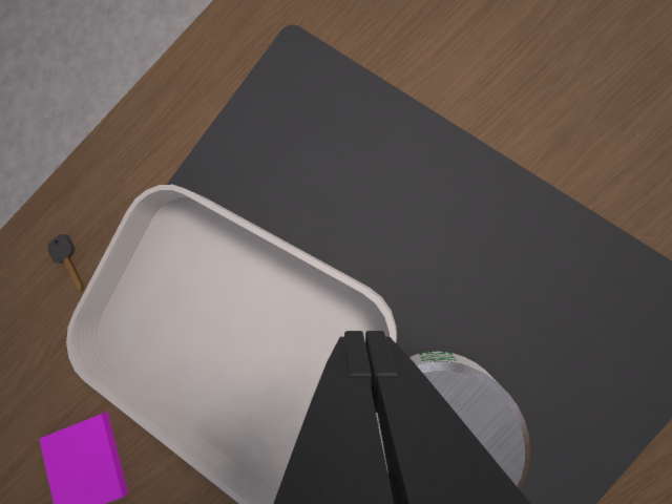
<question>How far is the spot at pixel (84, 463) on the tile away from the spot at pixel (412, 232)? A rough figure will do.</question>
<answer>31 cm</answer>
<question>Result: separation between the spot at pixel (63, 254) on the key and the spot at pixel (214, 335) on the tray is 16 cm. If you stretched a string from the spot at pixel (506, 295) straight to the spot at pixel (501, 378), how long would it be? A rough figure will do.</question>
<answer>5 cm</answer>
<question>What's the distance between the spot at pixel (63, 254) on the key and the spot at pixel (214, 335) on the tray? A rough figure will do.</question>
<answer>16 cm</answer>
